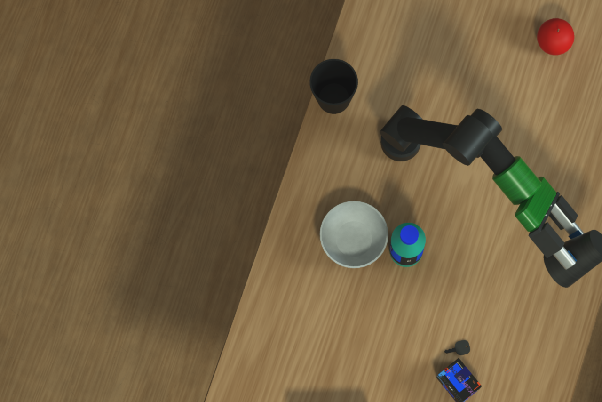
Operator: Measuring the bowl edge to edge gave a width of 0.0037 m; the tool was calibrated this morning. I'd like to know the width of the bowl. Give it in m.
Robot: 0.0037 m can't be right. It looks like about 0.11 m.
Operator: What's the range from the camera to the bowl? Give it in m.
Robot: Approximately 2.76 m.
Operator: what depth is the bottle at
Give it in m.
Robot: Approximately 2.63 m.
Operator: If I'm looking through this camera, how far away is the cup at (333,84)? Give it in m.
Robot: Approximately 2.82 m.
